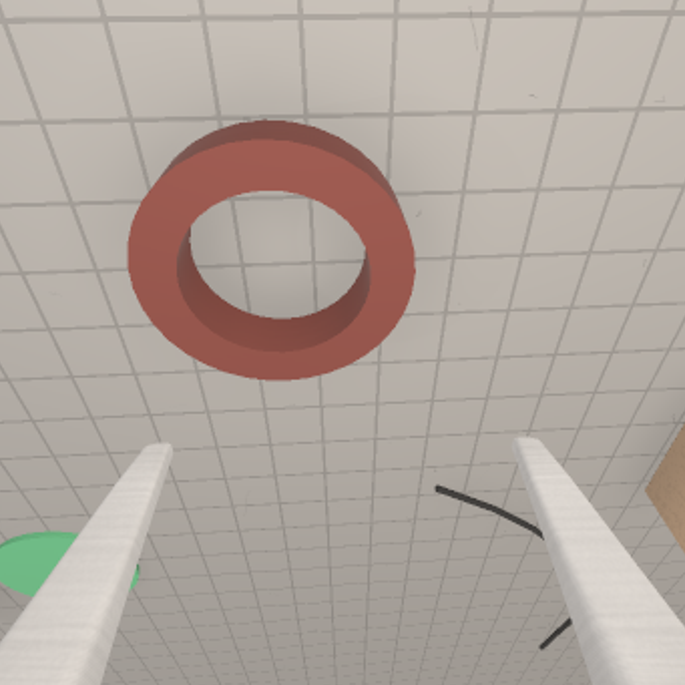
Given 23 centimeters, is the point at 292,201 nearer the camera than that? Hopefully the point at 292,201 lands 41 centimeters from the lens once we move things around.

Yes

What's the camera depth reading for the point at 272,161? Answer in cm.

15

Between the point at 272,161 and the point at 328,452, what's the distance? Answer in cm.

20

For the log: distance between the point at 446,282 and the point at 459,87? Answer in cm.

9

